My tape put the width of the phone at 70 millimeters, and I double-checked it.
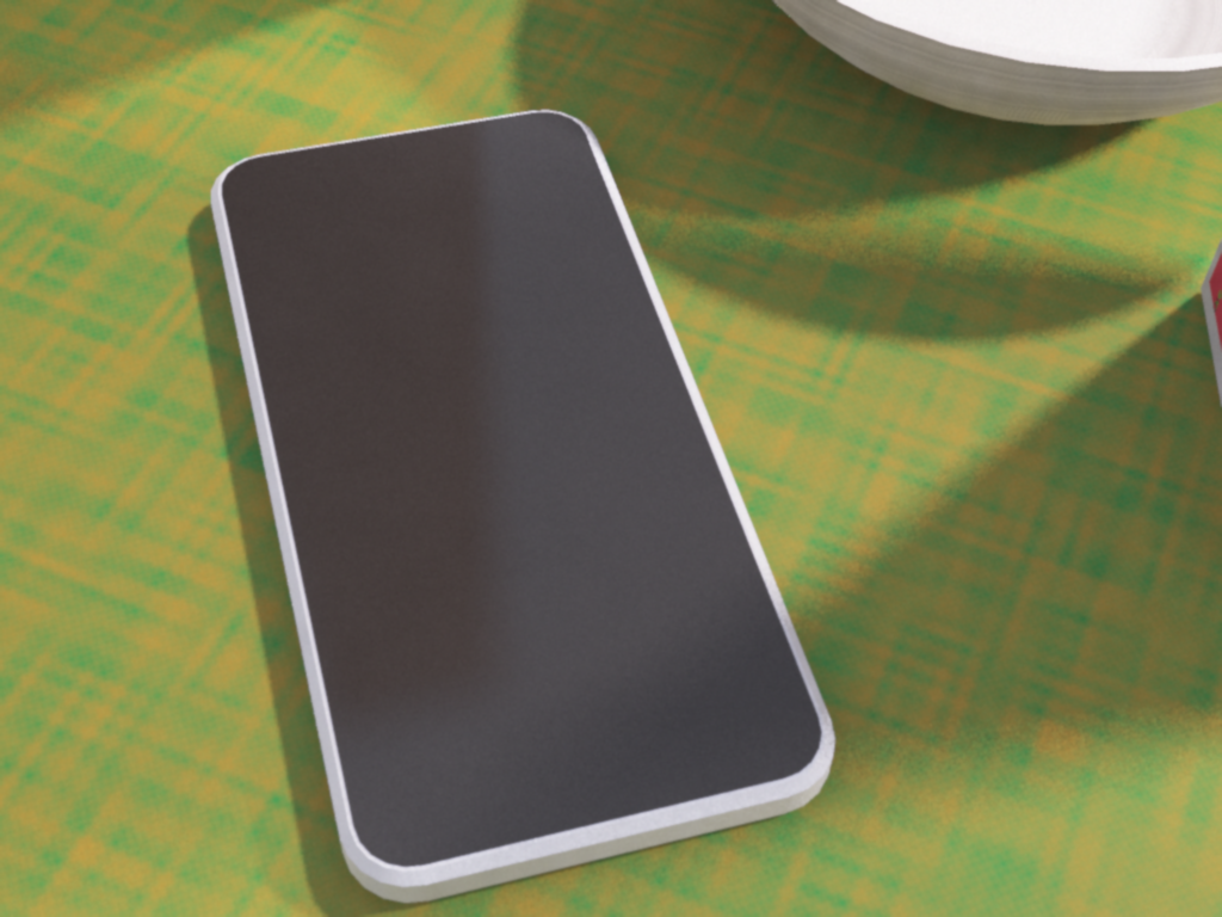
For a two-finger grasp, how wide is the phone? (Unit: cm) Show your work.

True size ~ 7.0 cm (your figure)
No estimate is needed, so the answer is 7.0 cm.
